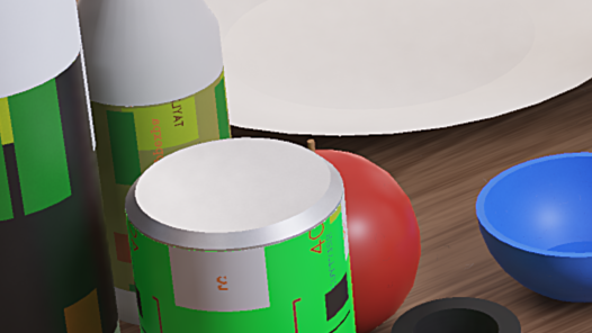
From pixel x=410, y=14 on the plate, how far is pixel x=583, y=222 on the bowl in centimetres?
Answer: 22.9
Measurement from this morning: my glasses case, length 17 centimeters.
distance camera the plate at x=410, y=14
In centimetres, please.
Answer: 123.4
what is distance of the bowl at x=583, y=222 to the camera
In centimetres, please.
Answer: 103.5
